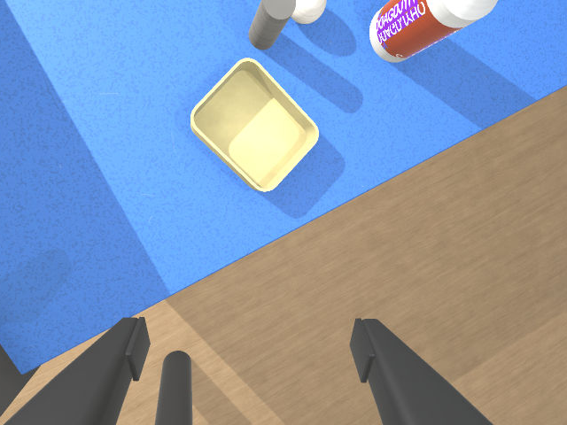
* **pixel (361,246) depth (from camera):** 45.5 inches
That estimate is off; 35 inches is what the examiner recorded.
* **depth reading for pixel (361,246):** 35 inches
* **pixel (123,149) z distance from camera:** 10.1 inches
